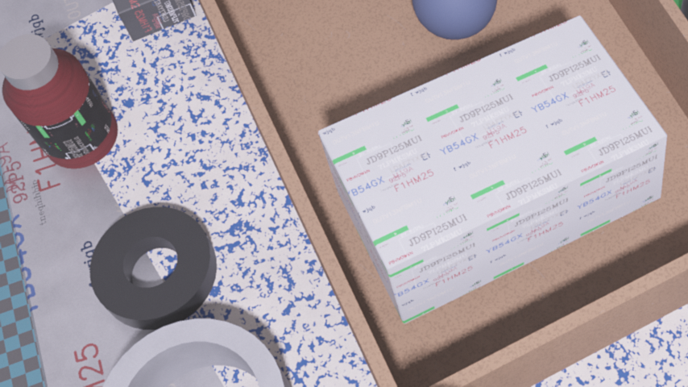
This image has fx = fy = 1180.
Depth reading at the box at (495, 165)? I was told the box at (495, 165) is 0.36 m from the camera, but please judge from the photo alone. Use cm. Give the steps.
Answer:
Real span ≈ 16.8 cm
Opposite edges: (357, 229), (636, 92)
Span in pixels = √((636 - 357)² + (229 - 92)²) = 311 px
Distance = focal length × real span / span in pixels = 1180 × 16.8 / 311 = 63.7 cm
